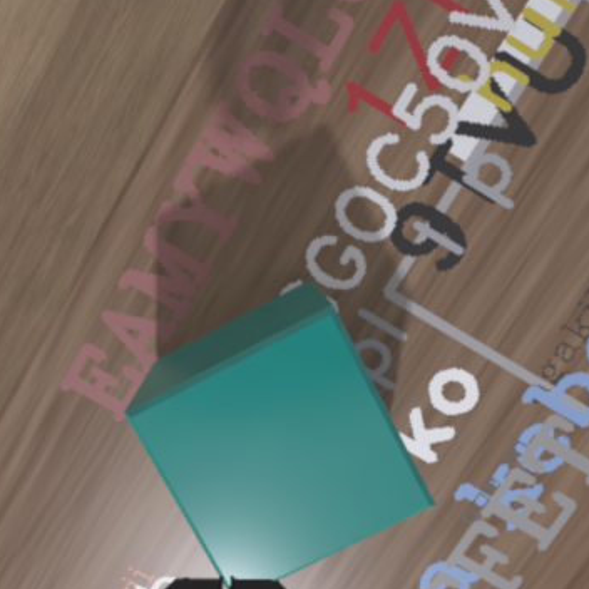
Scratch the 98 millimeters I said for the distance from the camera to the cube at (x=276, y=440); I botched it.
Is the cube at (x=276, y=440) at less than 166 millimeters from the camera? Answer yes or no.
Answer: Yes
